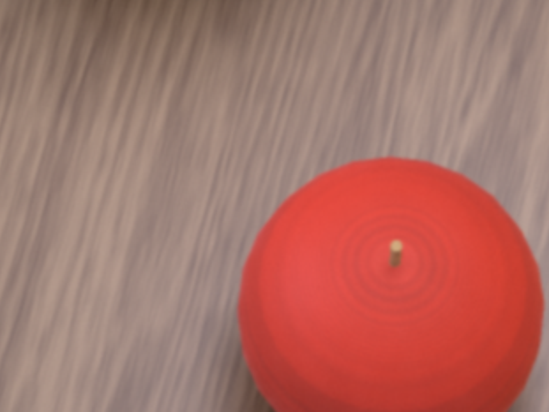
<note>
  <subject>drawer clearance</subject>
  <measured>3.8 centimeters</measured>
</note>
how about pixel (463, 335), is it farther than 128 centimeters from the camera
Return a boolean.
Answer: False
